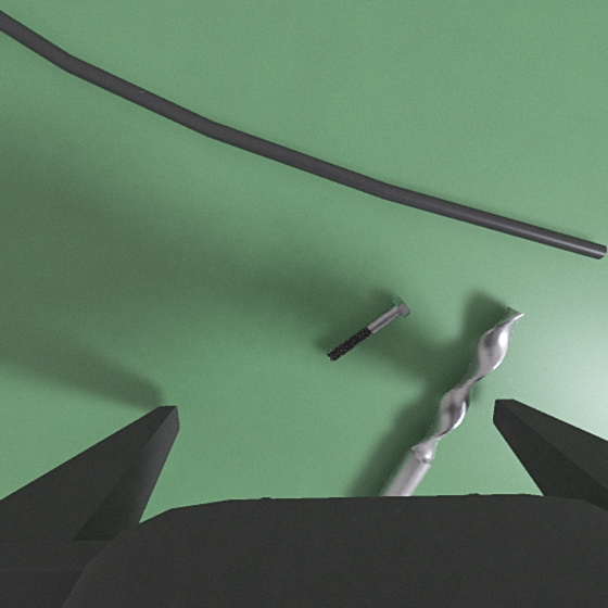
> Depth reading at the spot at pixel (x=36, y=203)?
Relative to the camera, the spot at pixel (x=36, y=203) sits at a depth of 120 mm.
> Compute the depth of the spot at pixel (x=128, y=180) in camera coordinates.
In camera coordinates, the spot at pixel (x=128, y=180) has a depth of 119 mm.
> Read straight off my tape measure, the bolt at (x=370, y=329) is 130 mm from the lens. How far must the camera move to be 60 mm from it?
That comes to 70 mm.
